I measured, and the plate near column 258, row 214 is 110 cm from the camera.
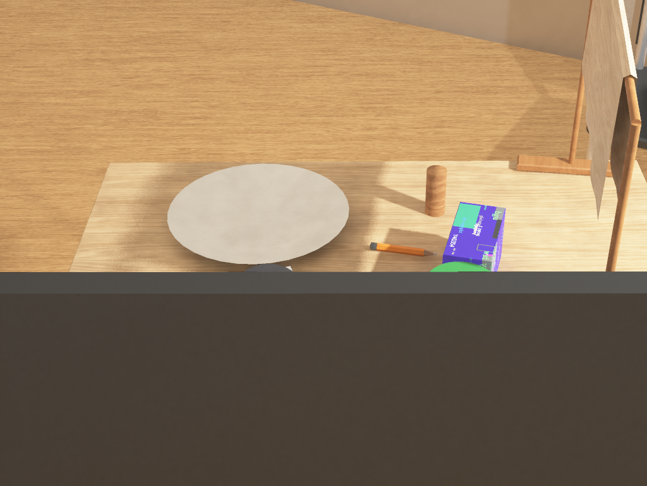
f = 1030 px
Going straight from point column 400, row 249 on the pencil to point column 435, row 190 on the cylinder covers 8.3 cm.
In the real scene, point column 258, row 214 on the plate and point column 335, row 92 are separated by 180.9 cm, point to point.
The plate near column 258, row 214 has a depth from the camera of 110 cm.
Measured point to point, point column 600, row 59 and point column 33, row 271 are 159.9 cm apart.
